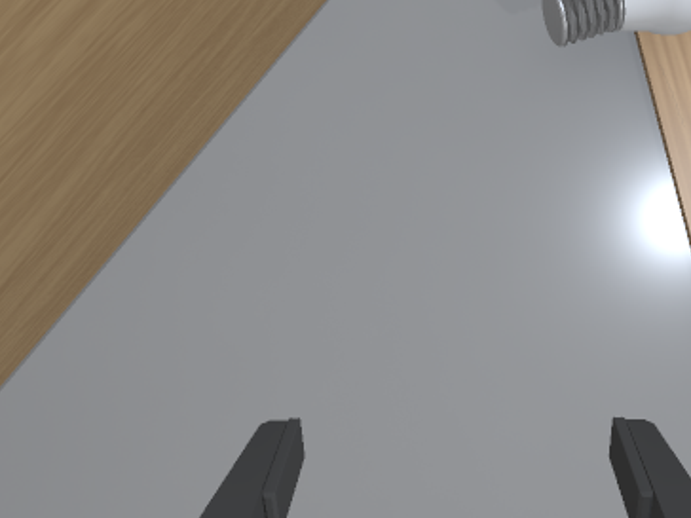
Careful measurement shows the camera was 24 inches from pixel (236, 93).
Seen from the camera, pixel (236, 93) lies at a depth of 24 inches.
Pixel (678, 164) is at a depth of 6.4 inches.
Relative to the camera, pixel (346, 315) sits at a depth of 6.8 inches.
